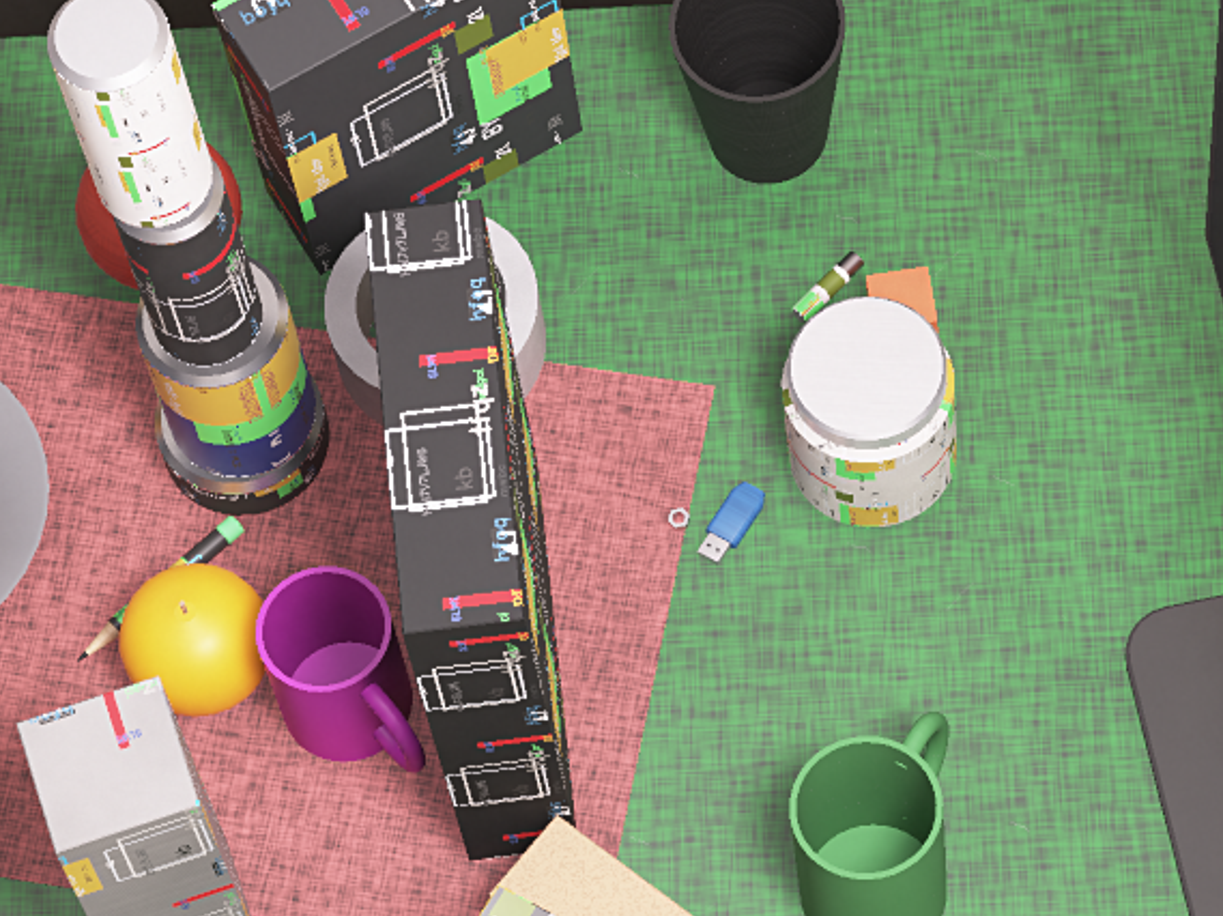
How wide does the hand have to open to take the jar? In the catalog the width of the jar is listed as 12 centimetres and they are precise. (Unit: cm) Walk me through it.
Physical span = 12.0 cm (your figure)
So the width is 12.0 cm.
